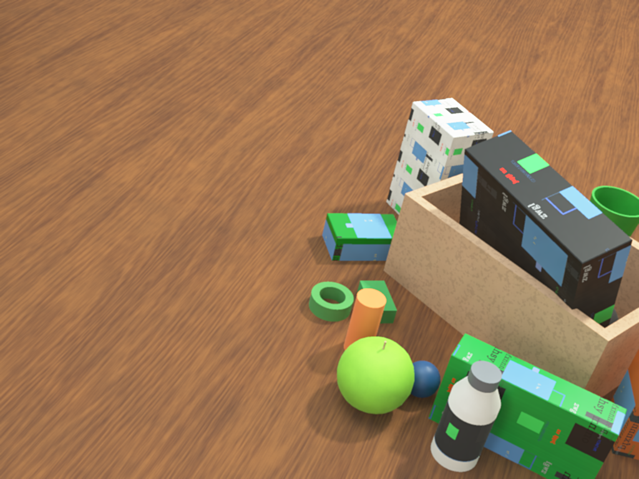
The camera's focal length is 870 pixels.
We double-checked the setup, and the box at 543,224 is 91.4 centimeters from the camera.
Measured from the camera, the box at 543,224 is 91.4 centimeters away.
